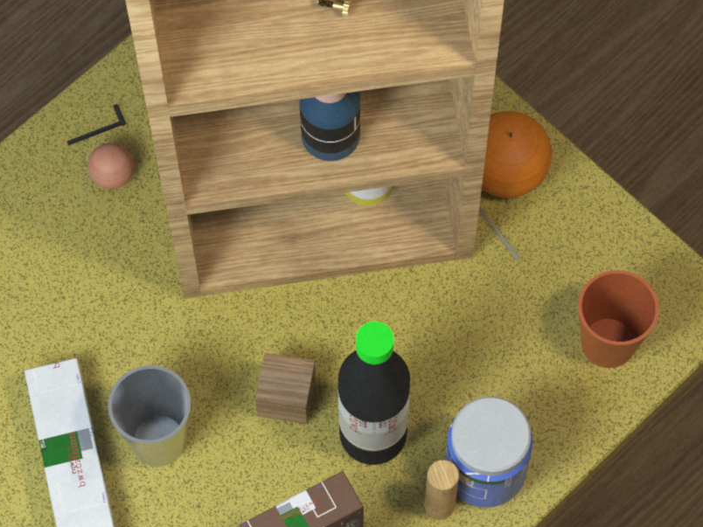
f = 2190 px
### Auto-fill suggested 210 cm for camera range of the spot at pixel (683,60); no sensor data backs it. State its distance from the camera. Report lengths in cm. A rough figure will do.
289 cm

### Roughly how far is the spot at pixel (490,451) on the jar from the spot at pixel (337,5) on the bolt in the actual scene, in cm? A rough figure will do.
41 cm

